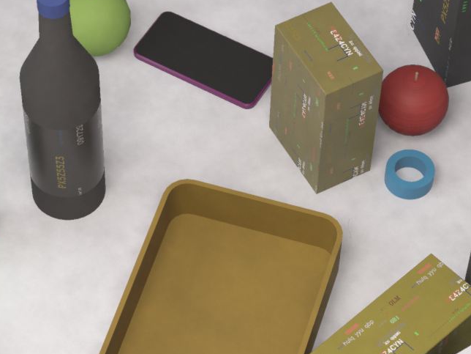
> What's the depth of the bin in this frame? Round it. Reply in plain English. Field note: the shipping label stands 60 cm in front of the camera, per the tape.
About 192 cm from the camera.
